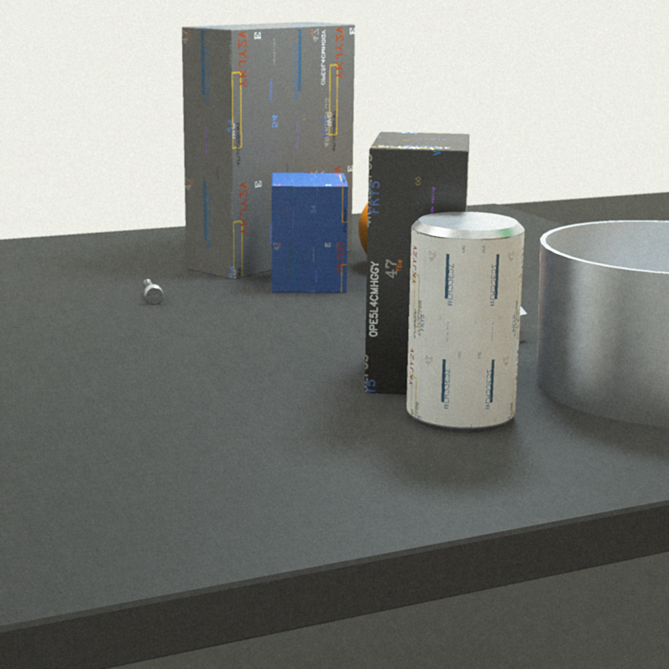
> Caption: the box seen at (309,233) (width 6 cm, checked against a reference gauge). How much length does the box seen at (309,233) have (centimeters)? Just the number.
9.9
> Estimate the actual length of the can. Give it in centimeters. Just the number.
12.7
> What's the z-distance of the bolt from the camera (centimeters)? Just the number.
103.6
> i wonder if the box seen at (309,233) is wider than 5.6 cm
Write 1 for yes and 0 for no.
1
